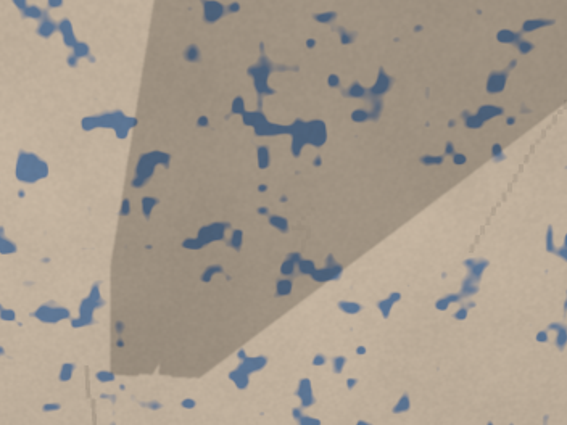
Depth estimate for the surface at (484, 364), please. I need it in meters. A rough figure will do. 0.16 metres
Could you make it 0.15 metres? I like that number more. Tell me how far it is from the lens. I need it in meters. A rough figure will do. 0.16 metres
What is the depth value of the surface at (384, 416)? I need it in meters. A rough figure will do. 0.16 metres
